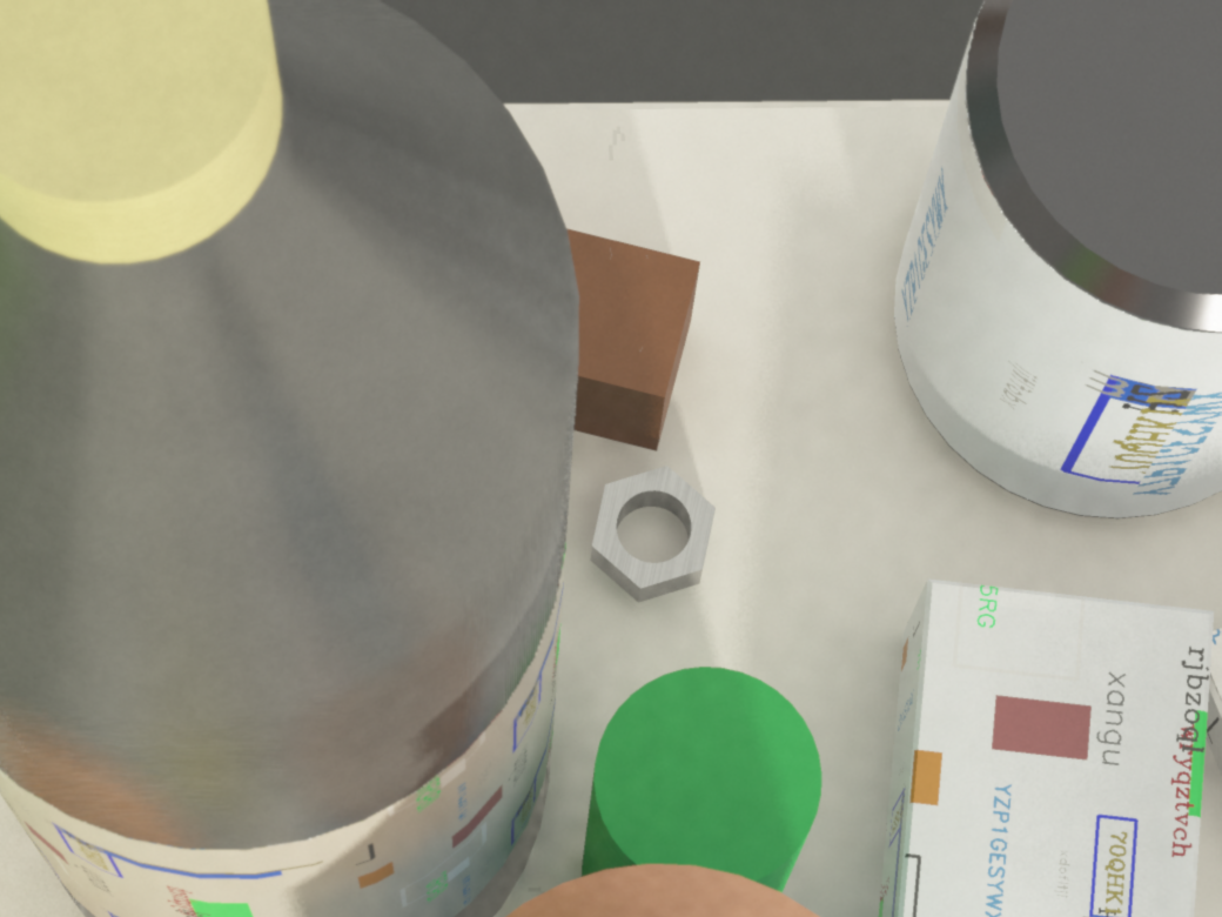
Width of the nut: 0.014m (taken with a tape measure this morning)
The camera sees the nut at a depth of 0.458m.
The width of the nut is 0.014m.
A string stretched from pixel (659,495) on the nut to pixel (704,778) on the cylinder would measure 0.074m.
